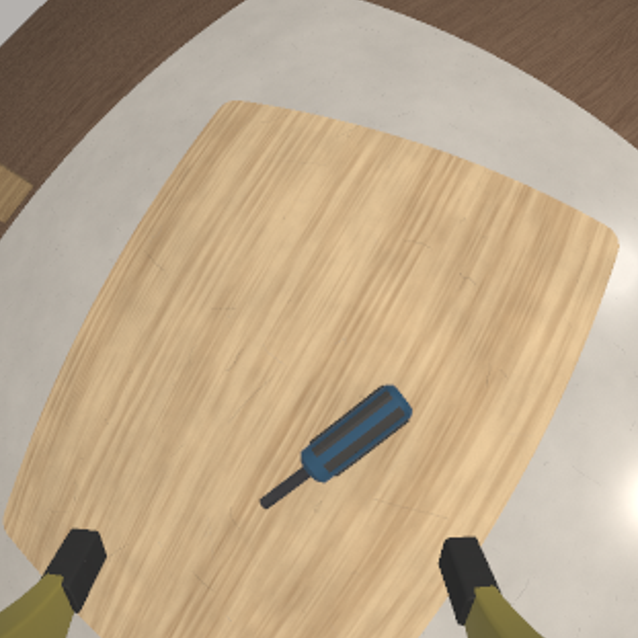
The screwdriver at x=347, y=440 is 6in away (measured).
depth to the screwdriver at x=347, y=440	6in.
